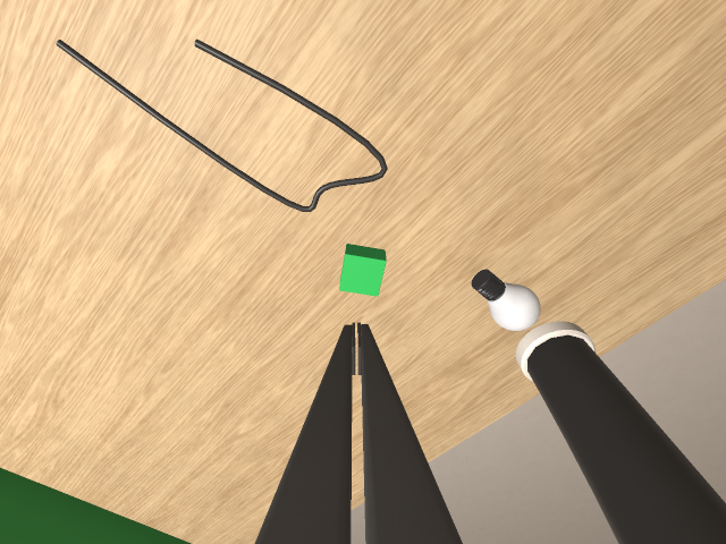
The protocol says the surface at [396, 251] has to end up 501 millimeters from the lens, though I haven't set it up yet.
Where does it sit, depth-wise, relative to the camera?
about 383 millimeters
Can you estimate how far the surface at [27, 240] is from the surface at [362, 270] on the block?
about 369 millimeters
